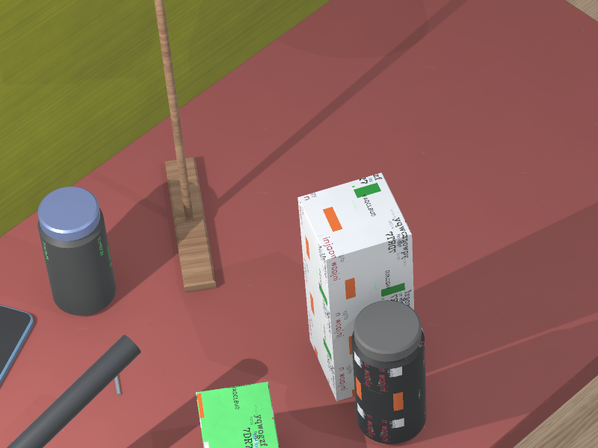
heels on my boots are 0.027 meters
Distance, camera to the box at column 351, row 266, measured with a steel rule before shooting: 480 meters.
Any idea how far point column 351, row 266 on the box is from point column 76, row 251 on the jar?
0.28 meters.

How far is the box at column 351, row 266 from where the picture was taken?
That 480 meters doesn't fit this picture. I'd estimate 2.11 meters.

